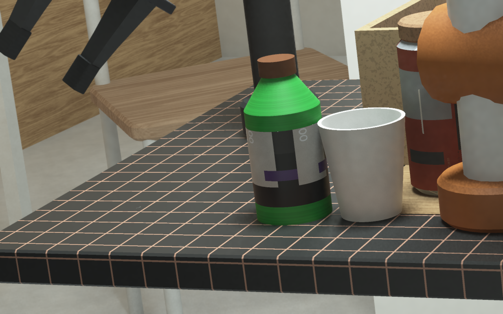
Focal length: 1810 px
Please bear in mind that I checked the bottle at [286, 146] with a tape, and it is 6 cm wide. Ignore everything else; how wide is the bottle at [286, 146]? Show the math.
Actual span = 6.0 cm (given)
There's nothing to calculate: the width is 6.0 cm.
